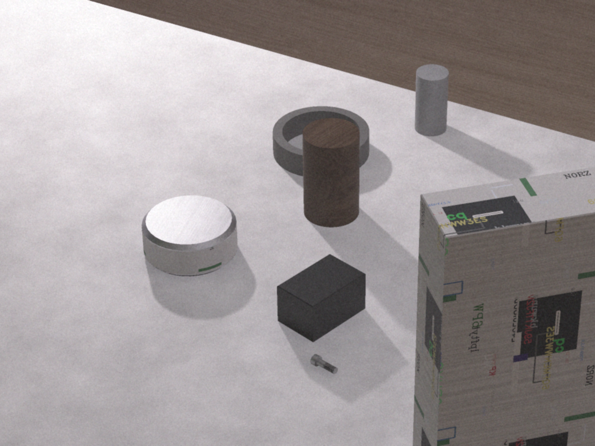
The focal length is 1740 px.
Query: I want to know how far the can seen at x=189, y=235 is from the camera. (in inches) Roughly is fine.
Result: 61
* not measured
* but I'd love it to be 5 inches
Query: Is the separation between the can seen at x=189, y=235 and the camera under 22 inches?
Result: no
